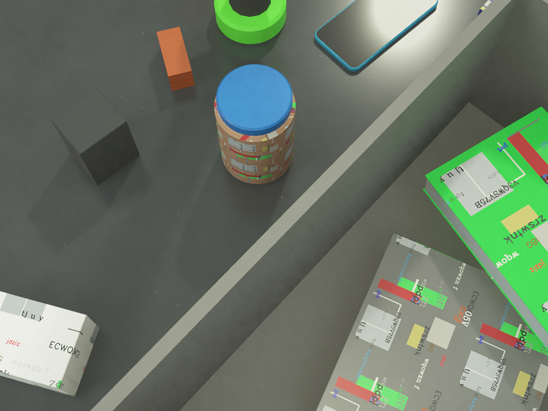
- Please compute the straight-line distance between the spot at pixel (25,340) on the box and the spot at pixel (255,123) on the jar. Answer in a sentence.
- In the real scene, the spot at pixel (25,340) on the box and the spot at pixel (255,123) on the jar are separated by 12.6 in, point to point.
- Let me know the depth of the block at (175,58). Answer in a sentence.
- The distance between the lens and the block at (175,58) is 35.4 in.
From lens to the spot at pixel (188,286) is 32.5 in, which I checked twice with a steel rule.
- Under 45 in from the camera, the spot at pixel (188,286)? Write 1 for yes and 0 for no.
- 1
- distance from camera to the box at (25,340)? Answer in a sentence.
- The z-distance from the camera to the box at (25,340) is 29.2 in.
